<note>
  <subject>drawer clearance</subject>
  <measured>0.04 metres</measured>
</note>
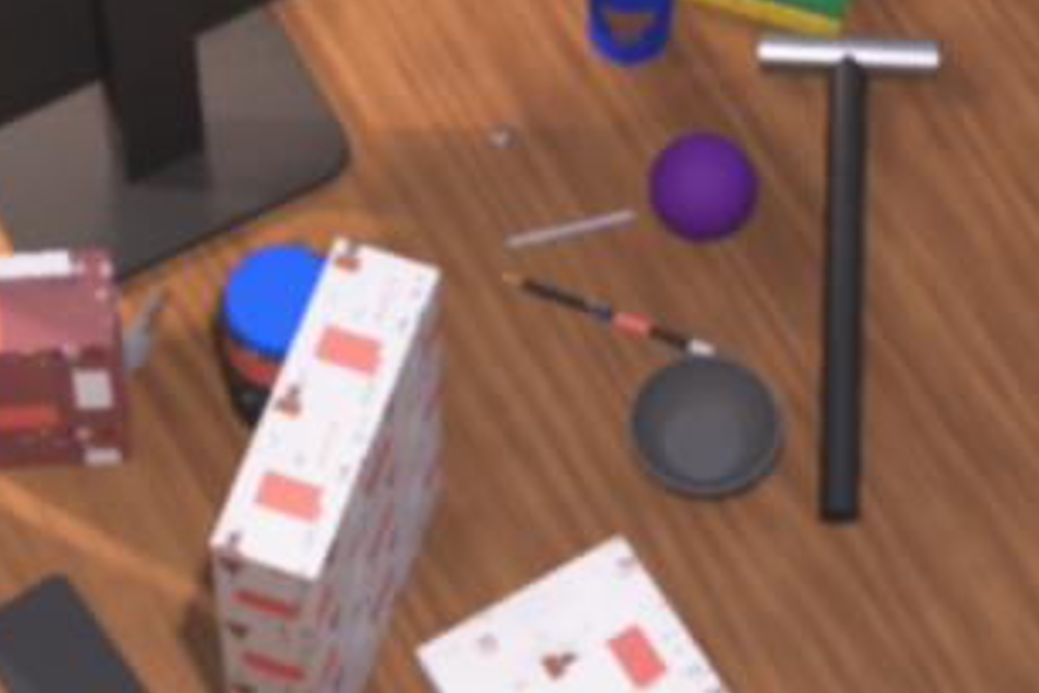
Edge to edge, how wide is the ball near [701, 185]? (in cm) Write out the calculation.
Depth ≈ 307.7 cm
Opposite edges: (650, 186), (755, 186)
Size in the image = 755 − 650 = 105 px
Focal length ≈ 5020 px
Physical size = depth × size in the image / focal length = 307.7 × 105 / 5020 = 6.4 cm
